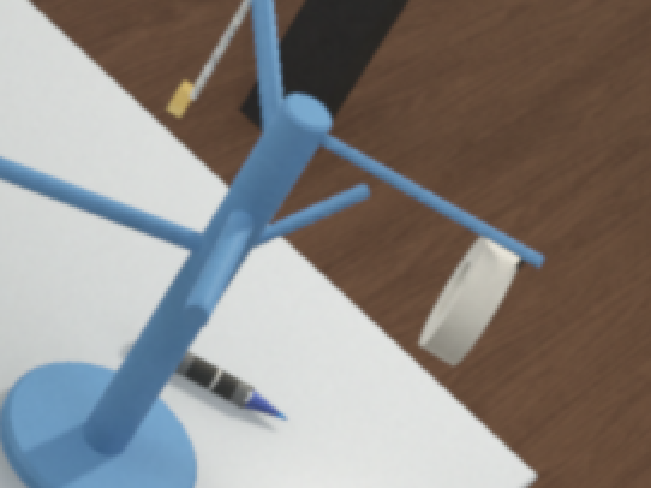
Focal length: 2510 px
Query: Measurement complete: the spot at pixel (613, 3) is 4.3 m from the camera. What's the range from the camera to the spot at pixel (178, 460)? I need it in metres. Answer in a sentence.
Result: The z-distance from the camera to the spot at pixel (178, 460) is 1.64 m.
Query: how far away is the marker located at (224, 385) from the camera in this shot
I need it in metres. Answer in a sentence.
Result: The camera is separated from the marker located at (224, 385) by 1.71 m.
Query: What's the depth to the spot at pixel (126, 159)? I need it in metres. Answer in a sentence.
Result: Measured from the camera, the spot at pixel (126, 159) is 1.86 m away.
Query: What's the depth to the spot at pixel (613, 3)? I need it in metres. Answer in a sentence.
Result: The spot at pixel (613, 3) sits 4.3 m from the camera.
